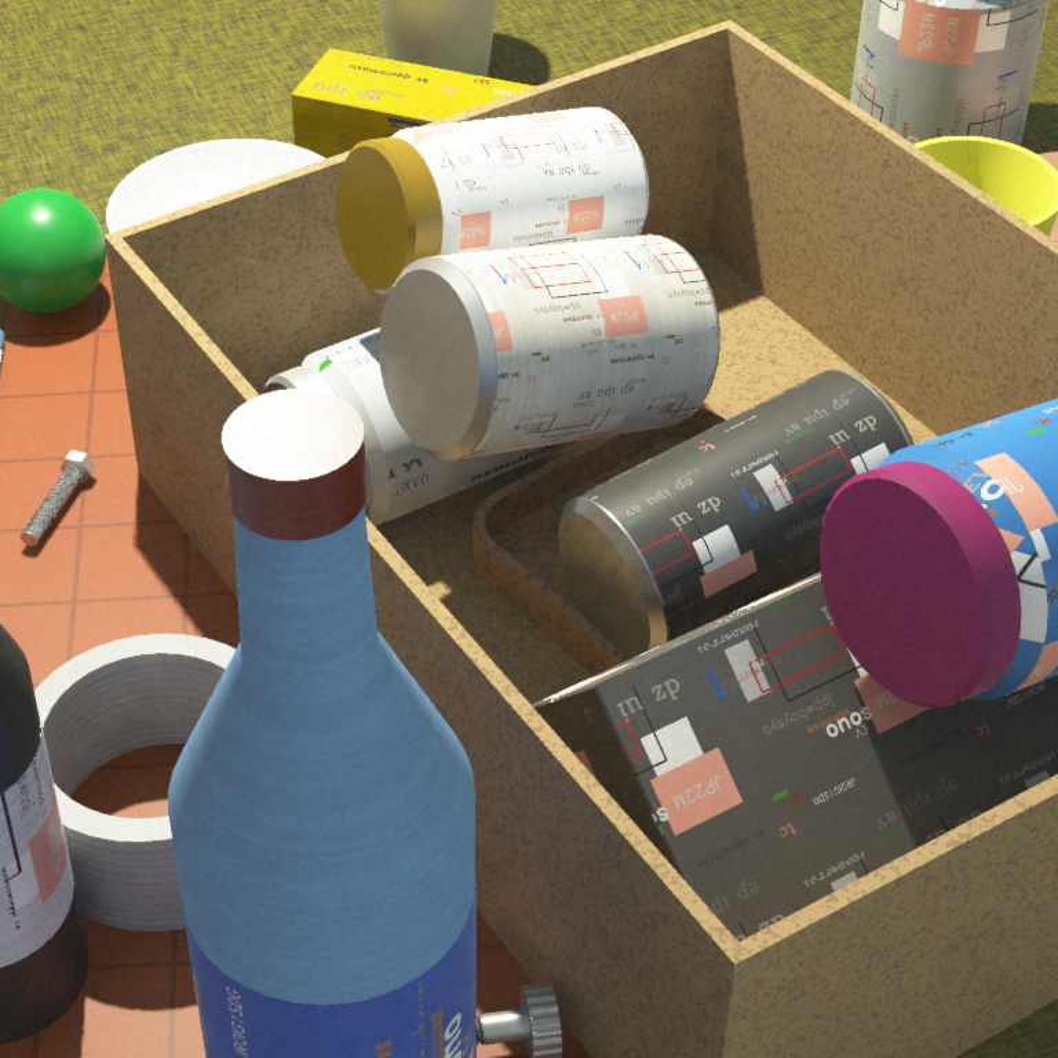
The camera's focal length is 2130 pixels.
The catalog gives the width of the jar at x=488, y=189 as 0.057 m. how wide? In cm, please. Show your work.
True size = 5.7 cm (as stated)
There's nothing to calculate: the width is 5.7 cm.
